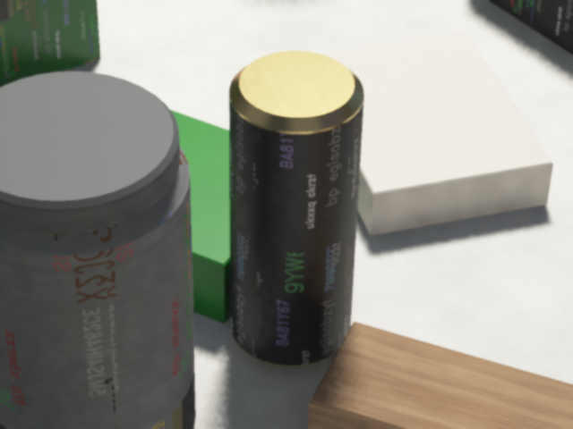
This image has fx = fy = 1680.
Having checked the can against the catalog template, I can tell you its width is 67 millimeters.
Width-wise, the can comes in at 67 millimeters.
